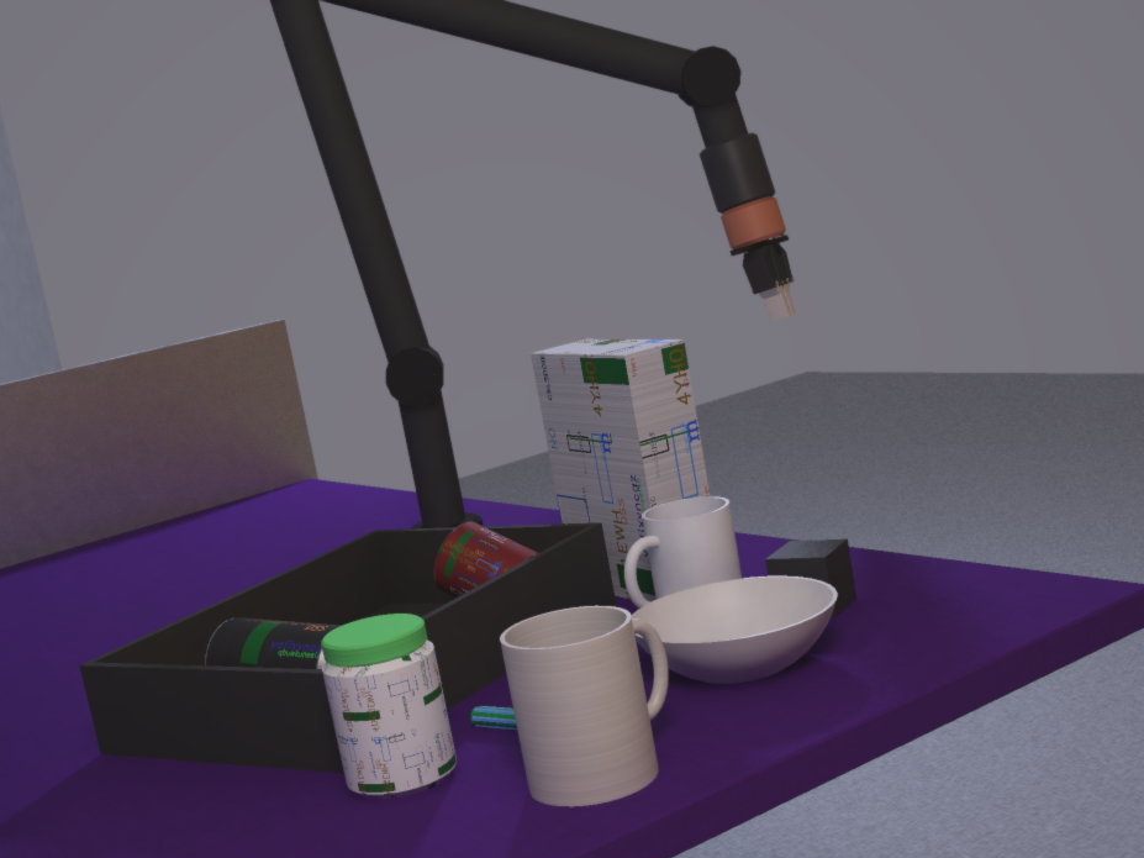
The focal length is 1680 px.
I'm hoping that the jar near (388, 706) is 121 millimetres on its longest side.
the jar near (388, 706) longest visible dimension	123 millimetres
